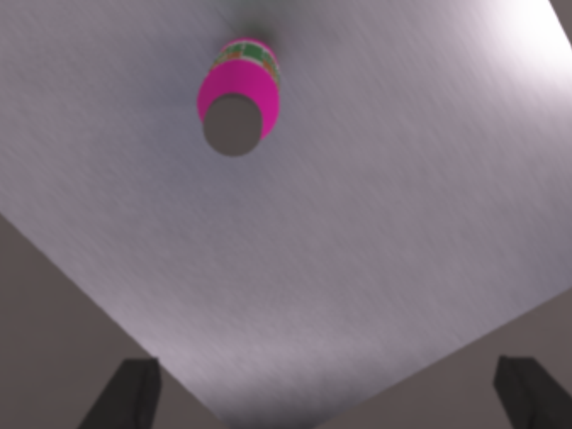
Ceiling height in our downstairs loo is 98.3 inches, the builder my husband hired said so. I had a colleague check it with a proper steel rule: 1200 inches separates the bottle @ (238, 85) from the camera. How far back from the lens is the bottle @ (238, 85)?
About 12.1 inches, going by the photo. Is 1200 inches a typo?
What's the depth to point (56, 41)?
Close to 16.4 inches.
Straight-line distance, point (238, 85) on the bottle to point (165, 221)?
Close to 7.8 inches.
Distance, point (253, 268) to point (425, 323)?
~6.5 inches
